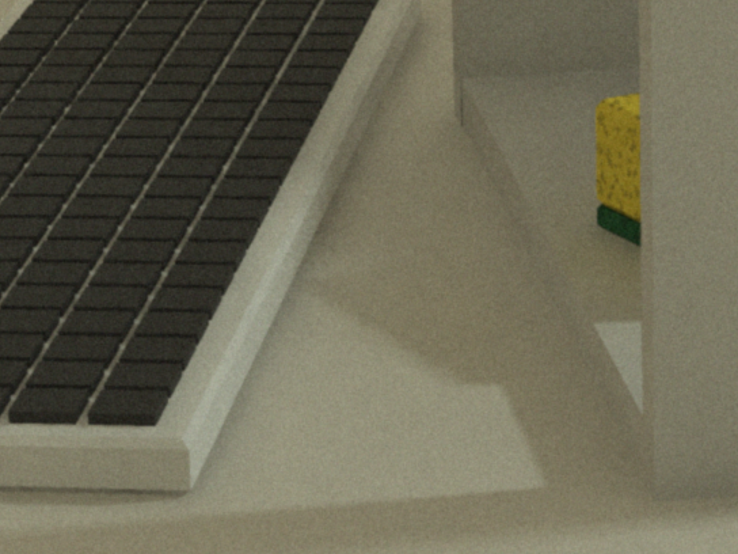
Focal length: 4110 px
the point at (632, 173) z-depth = 106.4 centimetres
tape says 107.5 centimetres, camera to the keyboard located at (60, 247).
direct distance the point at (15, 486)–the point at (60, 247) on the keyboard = 13.5 centimetres
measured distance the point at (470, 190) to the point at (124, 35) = 15.9 centimetres
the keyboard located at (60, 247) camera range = 107.5 centimetres
